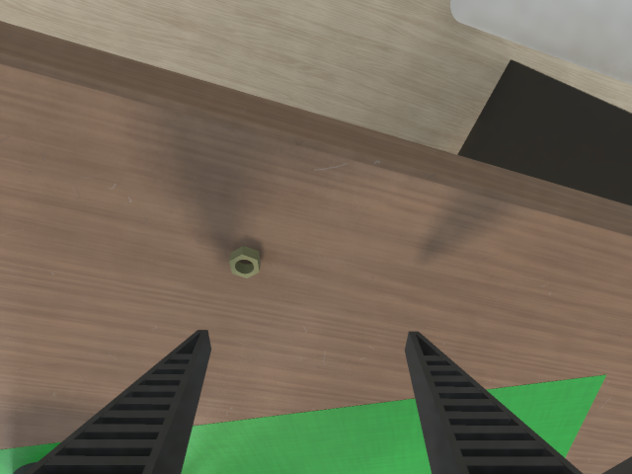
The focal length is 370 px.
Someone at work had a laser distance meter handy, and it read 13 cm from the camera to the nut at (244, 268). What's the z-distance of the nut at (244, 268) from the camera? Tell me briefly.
13 cm from the camera.
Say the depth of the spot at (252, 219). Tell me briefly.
12.1 cm from the camera.
